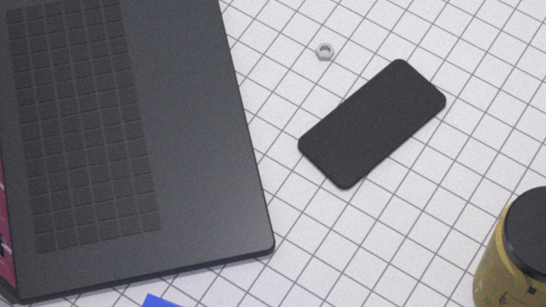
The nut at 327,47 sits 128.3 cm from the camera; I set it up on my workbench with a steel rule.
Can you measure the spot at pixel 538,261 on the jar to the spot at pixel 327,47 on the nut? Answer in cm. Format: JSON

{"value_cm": 39.7}

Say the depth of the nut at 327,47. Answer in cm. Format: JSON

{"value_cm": 128.3}

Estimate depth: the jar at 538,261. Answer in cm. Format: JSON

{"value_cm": 99.6}

